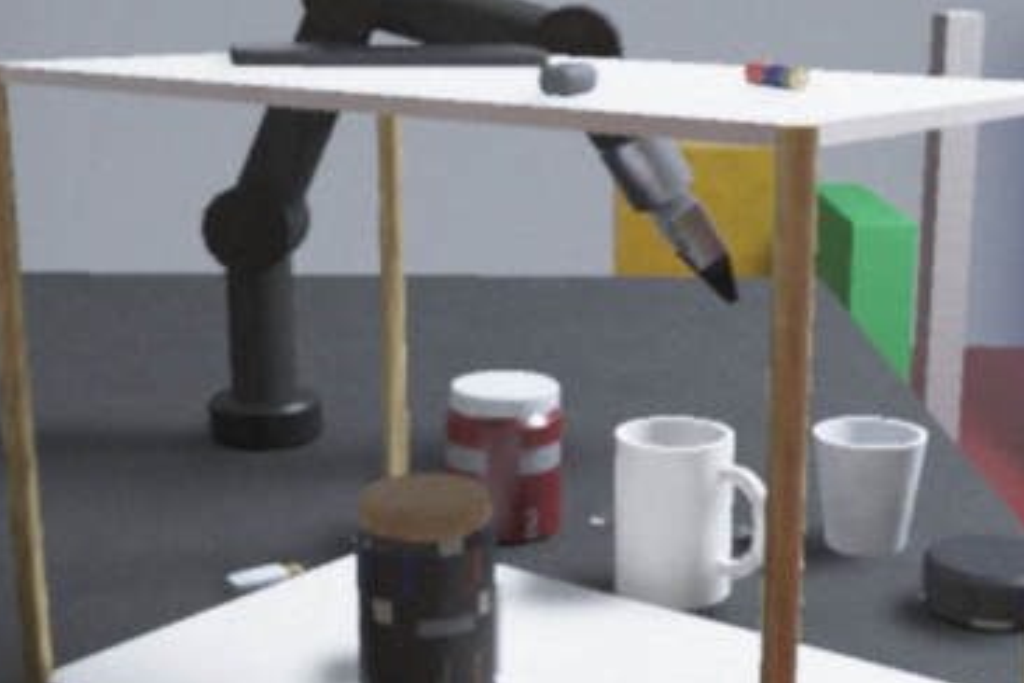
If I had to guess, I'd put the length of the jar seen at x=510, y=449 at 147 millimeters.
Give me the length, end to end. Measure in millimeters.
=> 112 millimeters
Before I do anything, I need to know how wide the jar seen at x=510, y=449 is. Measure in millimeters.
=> 73 millimeters
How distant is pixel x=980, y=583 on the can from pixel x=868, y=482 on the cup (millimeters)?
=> 135 millimeters
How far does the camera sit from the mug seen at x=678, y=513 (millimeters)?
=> 984 millimeters
